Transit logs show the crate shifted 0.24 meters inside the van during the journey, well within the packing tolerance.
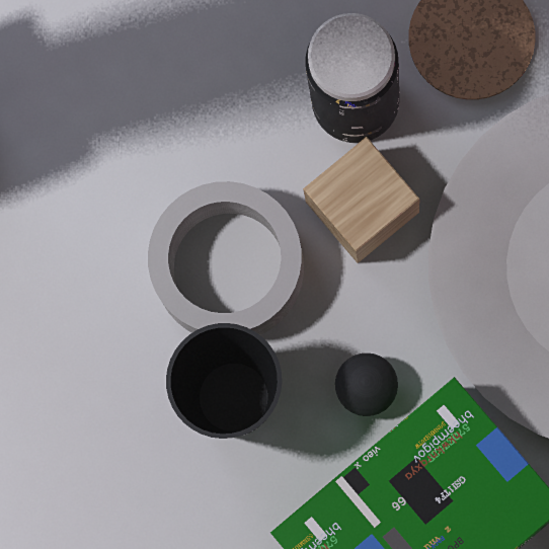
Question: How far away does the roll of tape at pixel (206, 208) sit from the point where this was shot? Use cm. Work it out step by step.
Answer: True span ≈ 10.4 cm
Edges: (148, 255), (303, 260)
Span in pixels = √((303 - 148)² + (260 - 255)²) = 155 px
Focal length ≈ 2890 px
Depth = focal length × true span / span in pixels = 2890 × 10.4 / 155 = 193.9 cm
